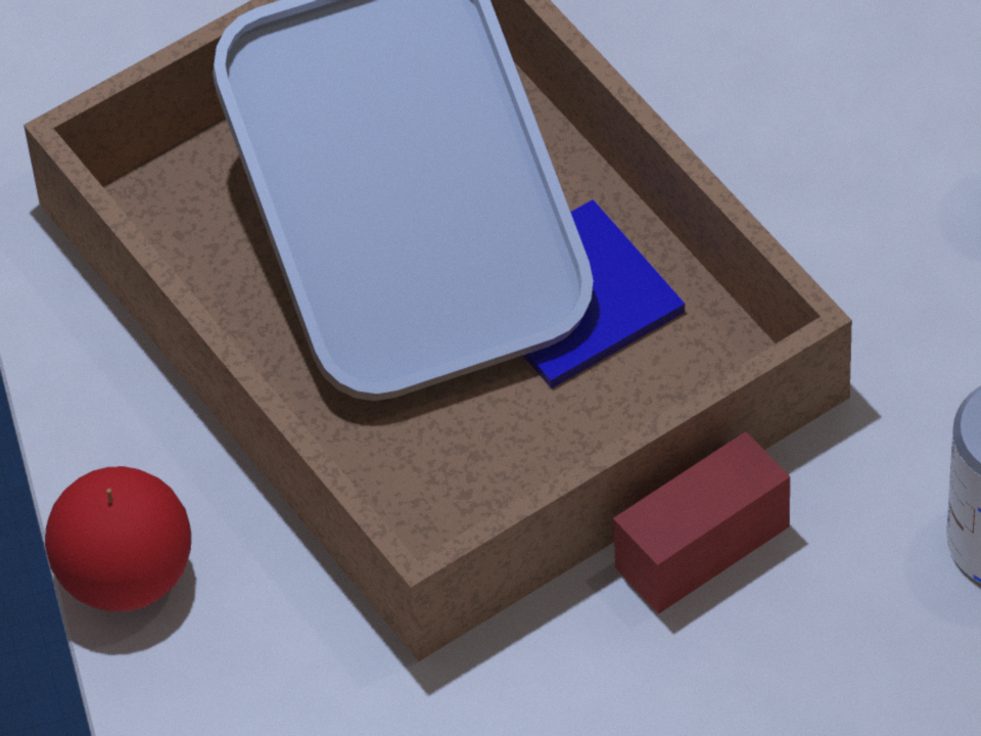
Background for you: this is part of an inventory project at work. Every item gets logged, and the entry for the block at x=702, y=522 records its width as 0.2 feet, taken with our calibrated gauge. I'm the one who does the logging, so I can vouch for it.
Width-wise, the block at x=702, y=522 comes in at 0.2 feet.
